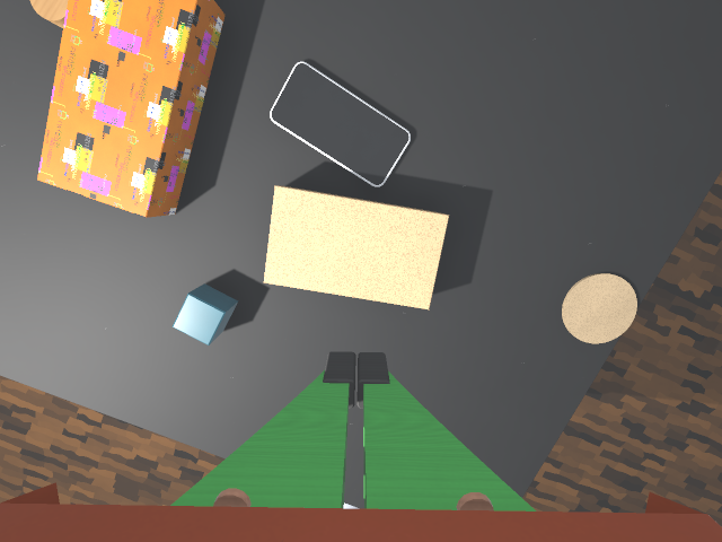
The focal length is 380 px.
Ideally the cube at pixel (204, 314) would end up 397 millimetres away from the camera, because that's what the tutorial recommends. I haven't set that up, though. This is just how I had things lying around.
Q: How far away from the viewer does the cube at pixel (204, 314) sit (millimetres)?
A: About 411 millimetres.
